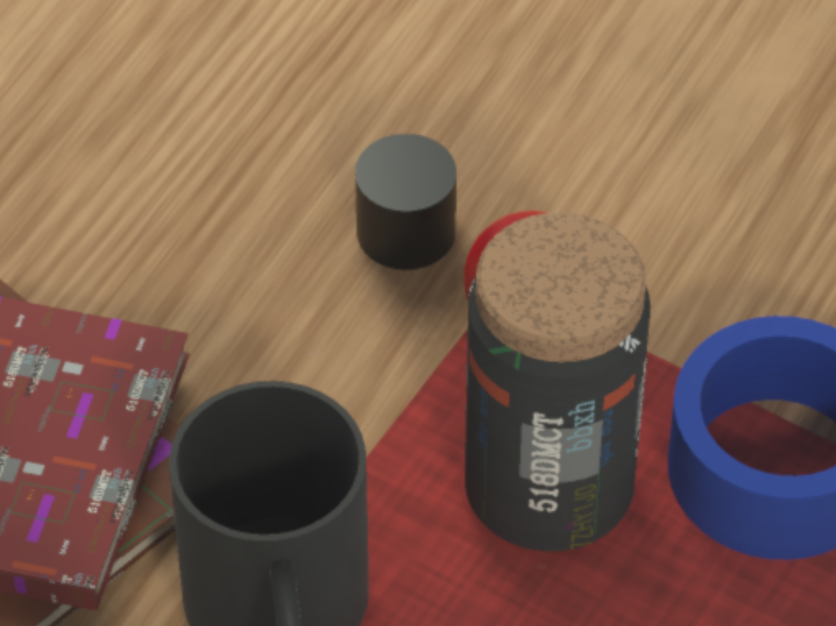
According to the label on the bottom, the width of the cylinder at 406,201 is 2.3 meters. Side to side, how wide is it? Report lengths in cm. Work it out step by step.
2.3 meters can't be right, so I'll go by the picture.
Distance ~ 149.8 cm
Edges: (357, 201), (455, 201)
Apparent size = 455 - 357 = 98 px
Focal length ~ 3270 px
Real size = distance * apparent size / focal length = 149.8 * 98 / 3270 = 4.5 cm
